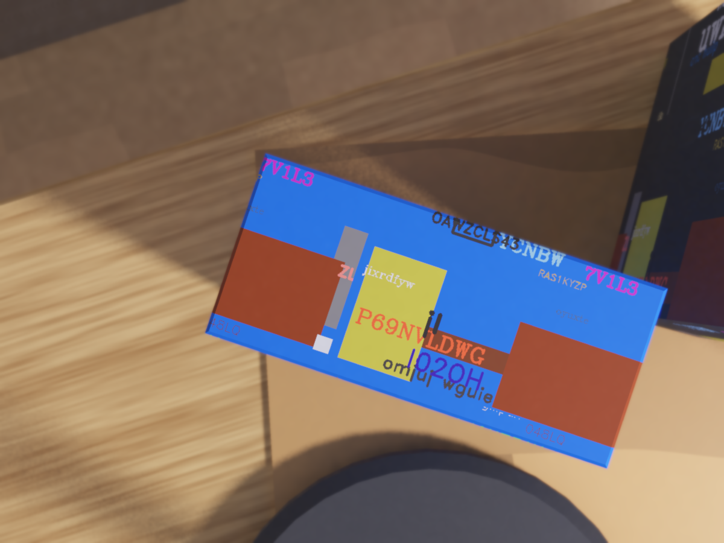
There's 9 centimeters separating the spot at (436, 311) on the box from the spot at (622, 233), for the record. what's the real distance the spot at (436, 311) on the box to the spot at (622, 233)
9 centimeters

